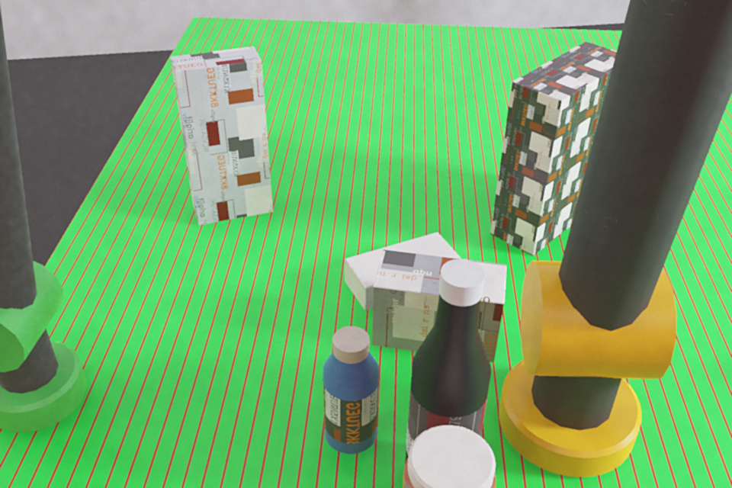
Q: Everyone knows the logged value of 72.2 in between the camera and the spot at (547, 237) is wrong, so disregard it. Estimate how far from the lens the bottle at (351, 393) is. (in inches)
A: The distance from the camera to the bottle at (351, 393) is 25 in.
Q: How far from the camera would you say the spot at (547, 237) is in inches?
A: The spot at (547, 237) is at a depth of 36 in.
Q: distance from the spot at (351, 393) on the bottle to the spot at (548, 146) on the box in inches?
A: In the real scene, the spot at (351, 393) on the bottle and the spot at (548, 146) on the box are separated by 14.1 in, point to point.
